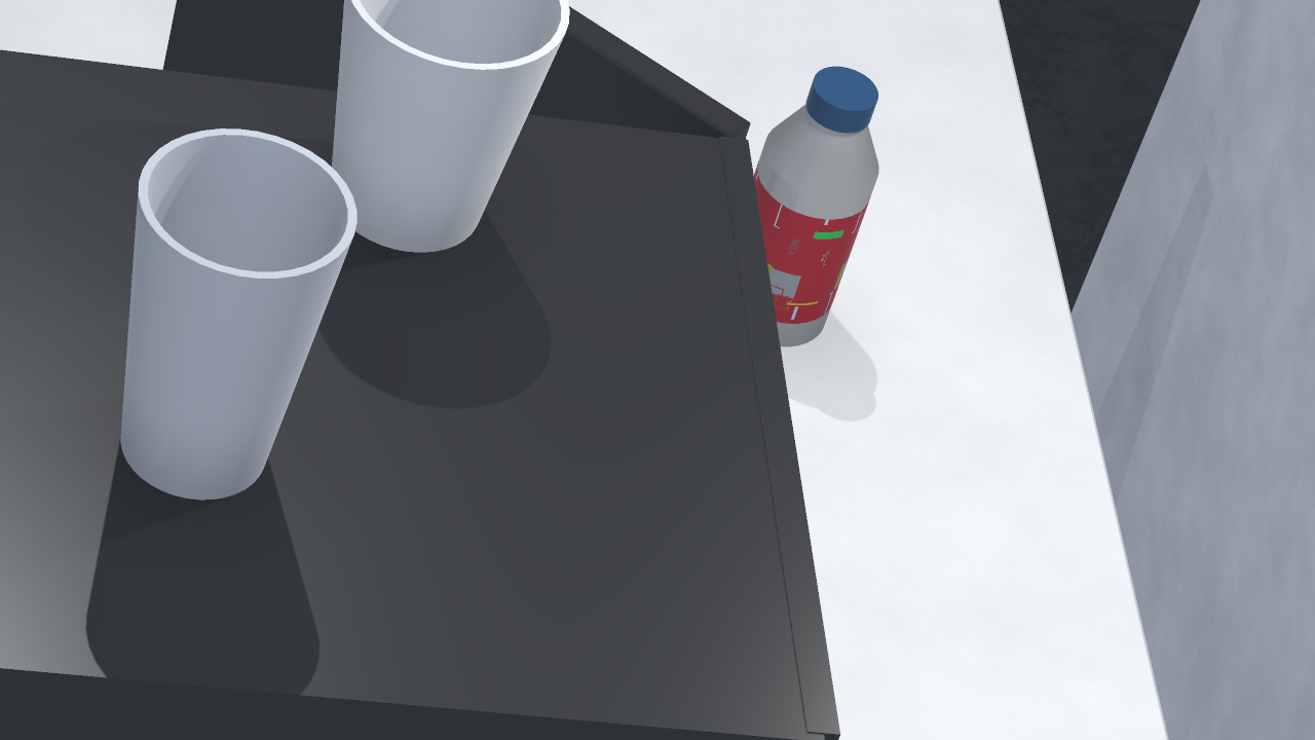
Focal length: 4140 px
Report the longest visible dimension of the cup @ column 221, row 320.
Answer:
Approx. 0.4 feet
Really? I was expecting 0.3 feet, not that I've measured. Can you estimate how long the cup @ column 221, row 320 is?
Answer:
Approx. 0.4 feet
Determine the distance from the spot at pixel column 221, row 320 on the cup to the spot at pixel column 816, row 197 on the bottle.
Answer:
Approx. 1.9 feet
